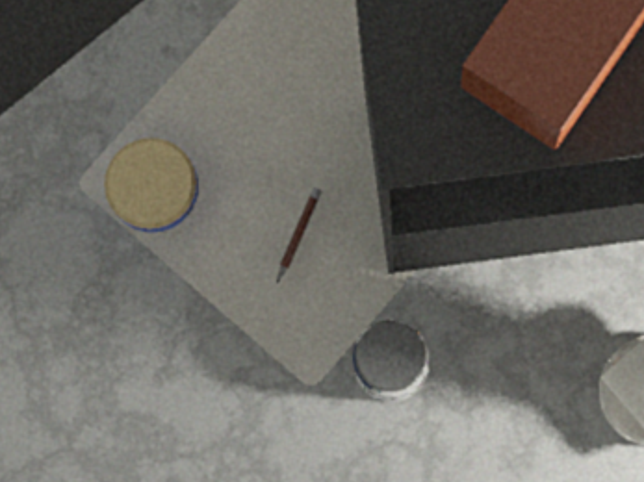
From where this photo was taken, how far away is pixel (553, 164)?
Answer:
roughly 161 cm
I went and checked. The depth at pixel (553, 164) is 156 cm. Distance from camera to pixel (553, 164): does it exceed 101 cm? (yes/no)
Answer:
yes
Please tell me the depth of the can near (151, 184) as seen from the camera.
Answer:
roughly 203 cm
